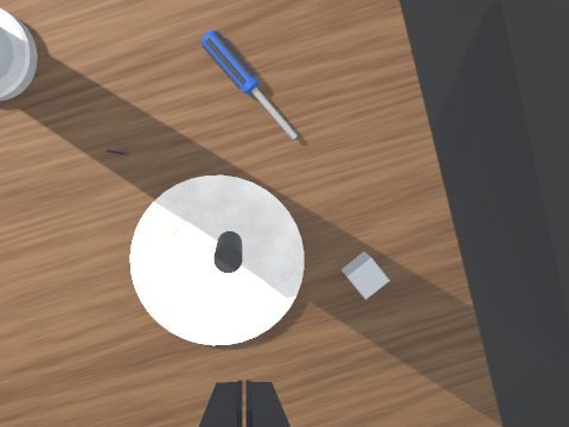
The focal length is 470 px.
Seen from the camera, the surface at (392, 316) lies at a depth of 53.1 cm.
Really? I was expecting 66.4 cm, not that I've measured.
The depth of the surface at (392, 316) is 53.1 cm.
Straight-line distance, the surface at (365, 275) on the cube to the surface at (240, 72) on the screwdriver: 23.8 cm.
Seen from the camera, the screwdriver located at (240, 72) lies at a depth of 46 cm.
